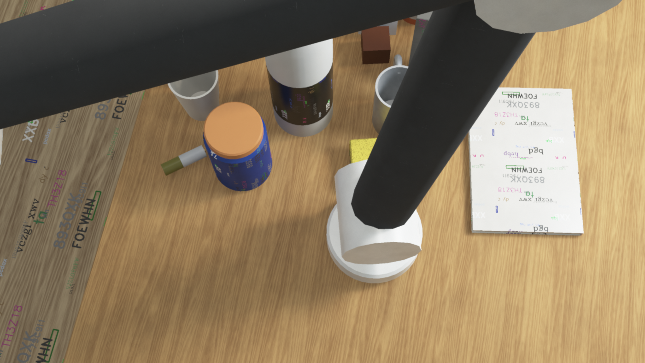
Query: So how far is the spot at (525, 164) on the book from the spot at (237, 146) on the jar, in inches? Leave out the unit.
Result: 16.3
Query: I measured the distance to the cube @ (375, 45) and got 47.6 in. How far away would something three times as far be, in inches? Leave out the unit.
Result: 142.8
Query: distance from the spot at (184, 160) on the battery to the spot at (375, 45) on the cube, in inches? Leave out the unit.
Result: 12.8
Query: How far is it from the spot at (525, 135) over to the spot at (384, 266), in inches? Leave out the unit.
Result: 11.4
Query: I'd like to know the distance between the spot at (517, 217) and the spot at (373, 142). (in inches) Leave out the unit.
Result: 8.9
